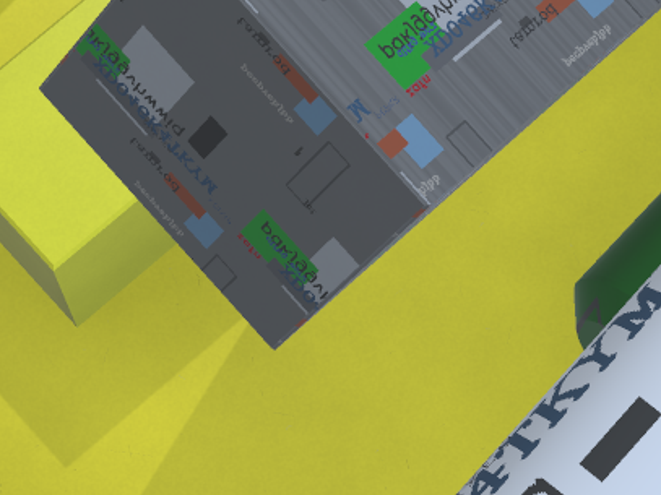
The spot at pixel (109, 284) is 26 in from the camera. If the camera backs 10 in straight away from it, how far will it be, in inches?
That would be 36 in.

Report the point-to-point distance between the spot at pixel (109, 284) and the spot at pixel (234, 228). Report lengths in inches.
It comes to 3 in.

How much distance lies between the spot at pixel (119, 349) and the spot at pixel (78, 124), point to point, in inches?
I get 2.9 in.

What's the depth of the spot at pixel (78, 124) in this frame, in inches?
Depth: 23.5 in.

